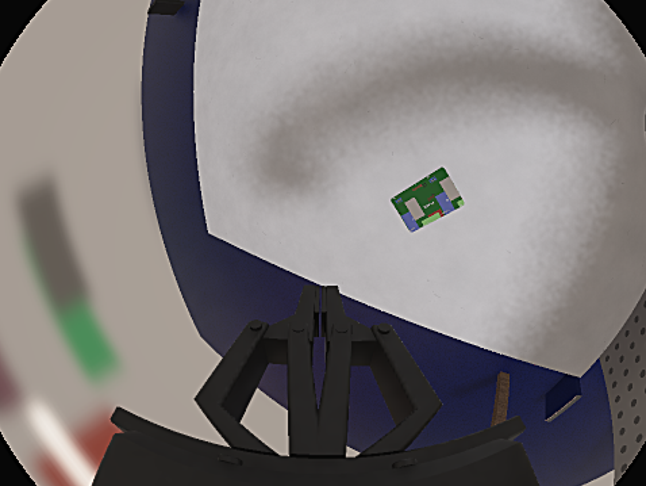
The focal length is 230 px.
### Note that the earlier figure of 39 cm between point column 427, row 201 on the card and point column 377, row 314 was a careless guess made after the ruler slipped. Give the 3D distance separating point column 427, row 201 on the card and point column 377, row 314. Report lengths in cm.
Around 131.4 cm.

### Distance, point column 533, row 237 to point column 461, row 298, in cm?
Around 13.6 cm.

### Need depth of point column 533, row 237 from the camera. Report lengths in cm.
Around 20.2 cm.

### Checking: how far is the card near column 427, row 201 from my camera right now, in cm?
Around 27.2 cm.

